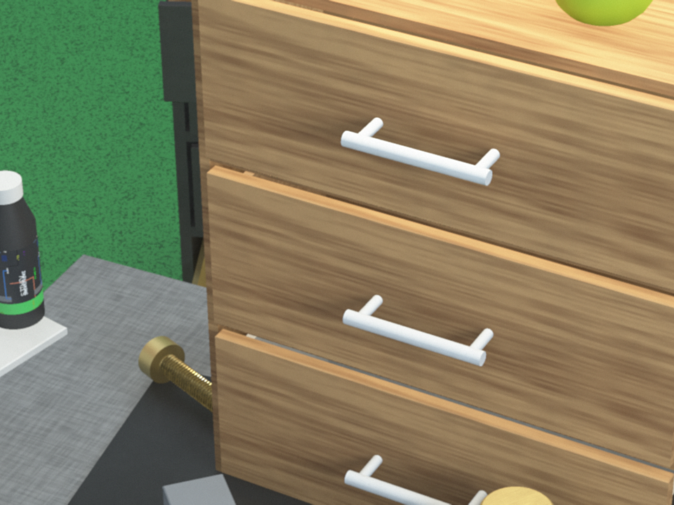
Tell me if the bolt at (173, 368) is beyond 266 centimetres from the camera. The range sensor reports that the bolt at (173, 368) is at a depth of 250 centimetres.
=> no
